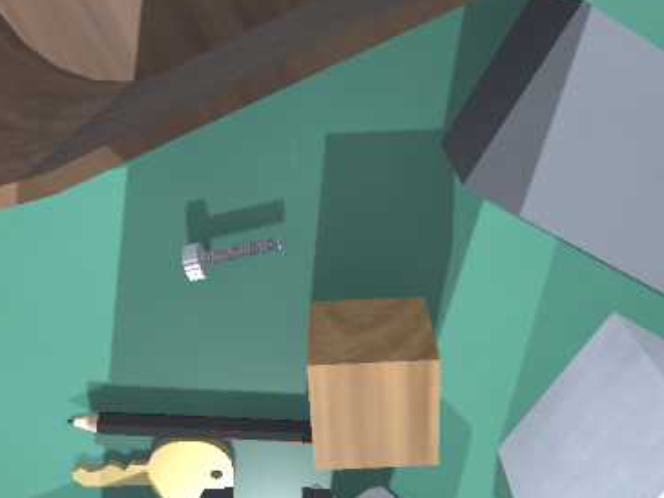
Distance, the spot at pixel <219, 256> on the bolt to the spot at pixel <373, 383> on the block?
0.05 m or so.
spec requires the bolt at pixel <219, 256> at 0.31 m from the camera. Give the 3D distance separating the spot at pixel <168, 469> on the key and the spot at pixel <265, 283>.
Close to 0.07 m.
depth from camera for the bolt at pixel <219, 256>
0.19 m or so.
